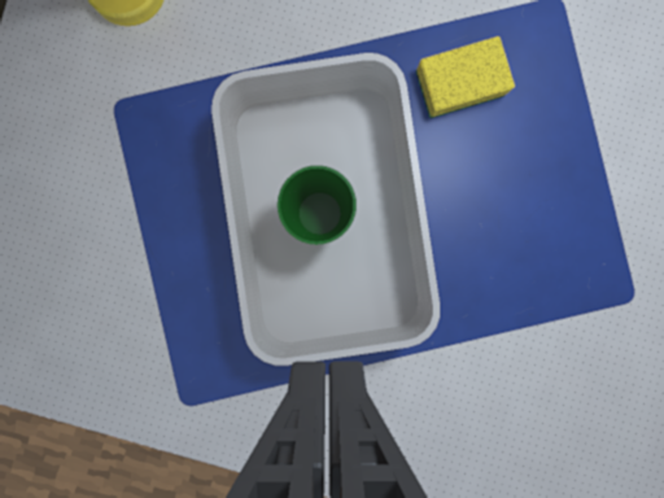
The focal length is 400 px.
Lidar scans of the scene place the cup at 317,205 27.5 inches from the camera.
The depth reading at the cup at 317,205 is 27.5 inches.
